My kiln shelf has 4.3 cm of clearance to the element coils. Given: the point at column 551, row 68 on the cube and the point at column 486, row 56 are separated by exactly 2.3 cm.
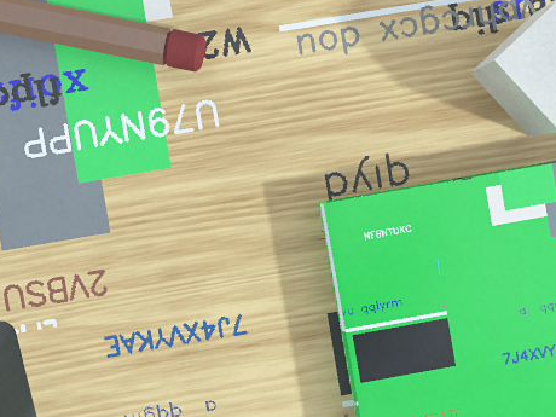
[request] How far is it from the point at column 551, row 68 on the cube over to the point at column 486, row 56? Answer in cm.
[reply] 2.3 cm
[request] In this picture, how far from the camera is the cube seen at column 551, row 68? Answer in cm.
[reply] 14.6 cm
